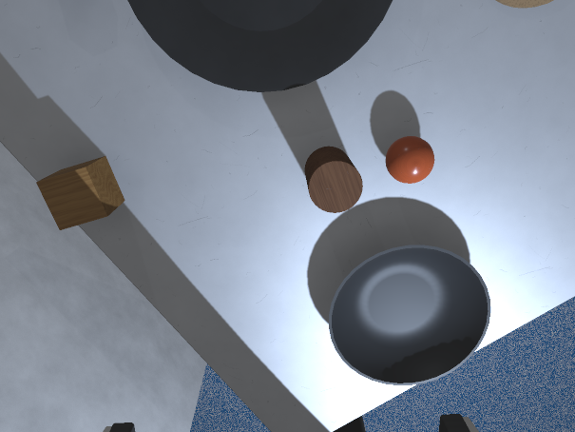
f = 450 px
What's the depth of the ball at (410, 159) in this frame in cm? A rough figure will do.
38 cm
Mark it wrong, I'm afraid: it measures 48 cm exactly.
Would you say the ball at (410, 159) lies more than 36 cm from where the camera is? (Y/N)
Y
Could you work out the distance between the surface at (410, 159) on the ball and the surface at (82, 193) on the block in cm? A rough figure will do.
36 cm
